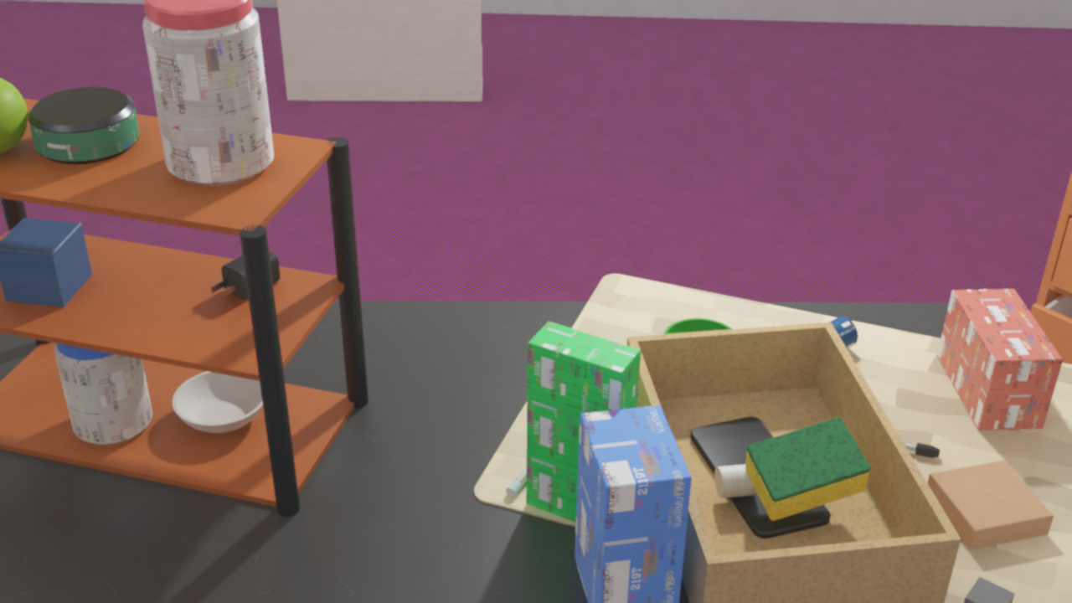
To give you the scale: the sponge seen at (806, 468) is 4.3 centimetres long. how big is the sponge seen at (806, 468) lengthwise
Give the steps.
Physical size = 4.3 cm (your figure)
There's nothing to calculate: the length is 4.3 cm.
